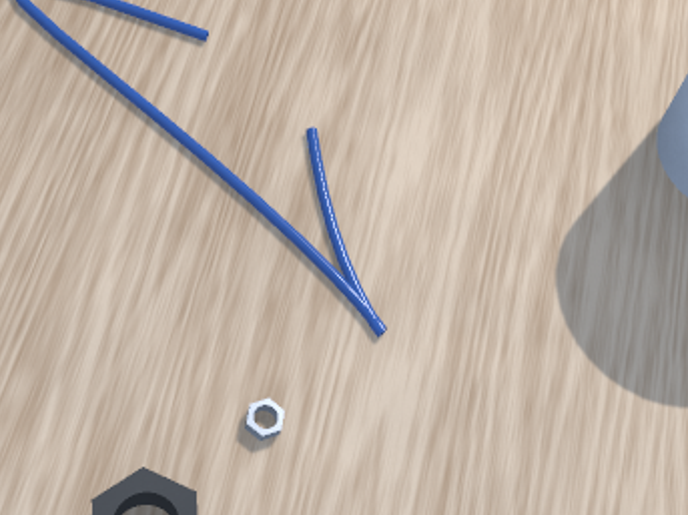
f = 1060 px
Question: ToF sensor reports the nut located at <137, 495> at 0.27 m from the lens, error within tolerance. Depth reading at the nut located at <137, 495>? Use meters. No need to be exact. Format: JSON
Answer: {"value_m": 0.27}

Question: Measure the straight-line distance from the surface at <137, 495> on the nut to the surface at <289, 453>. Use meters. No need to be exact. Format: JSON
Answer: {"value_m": 0.05}

